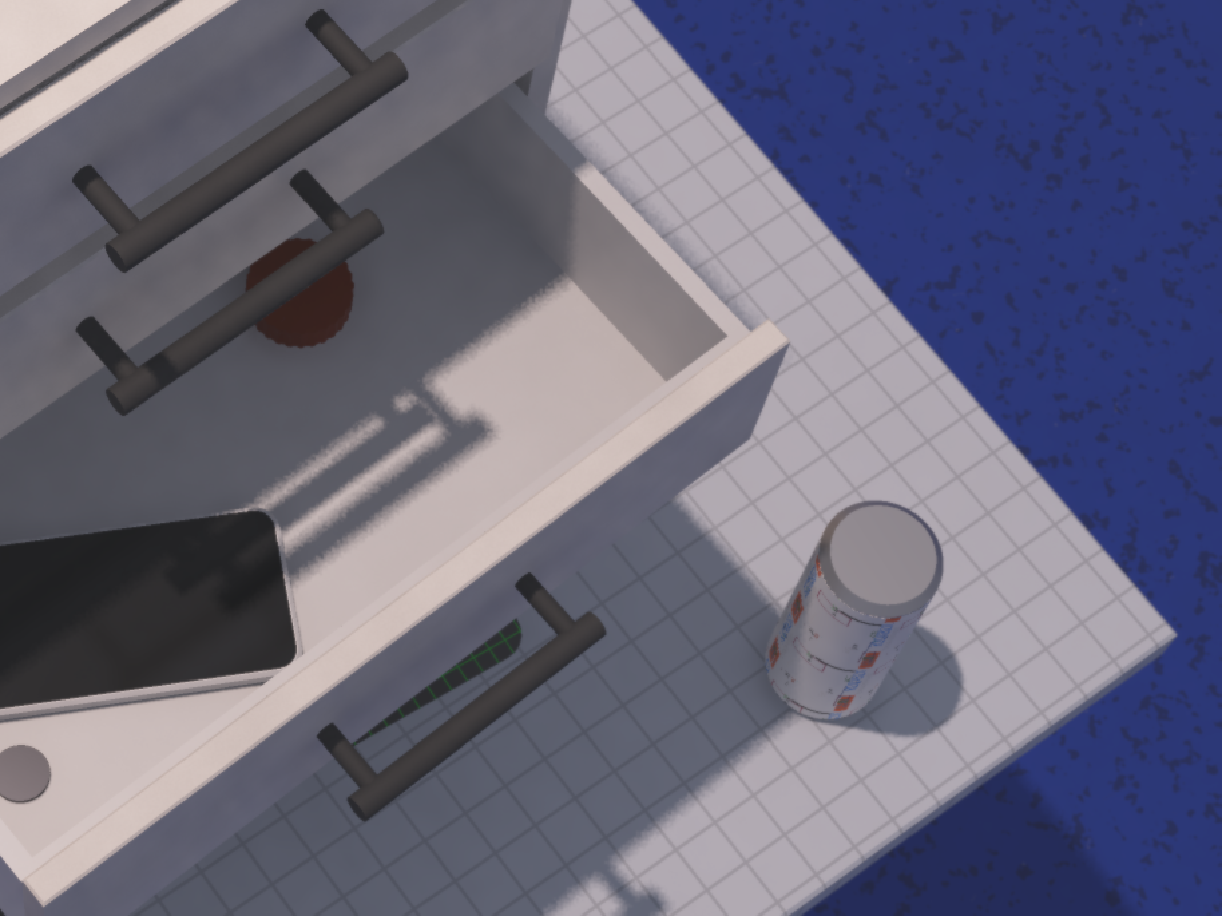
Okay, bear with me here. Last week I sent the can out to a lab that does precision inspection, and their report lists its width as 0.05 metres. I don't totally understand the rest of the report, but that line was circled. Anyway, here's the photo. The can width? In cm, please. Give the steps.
Physical size = 5.0 cm (given)
So the width is 5.0 cm.
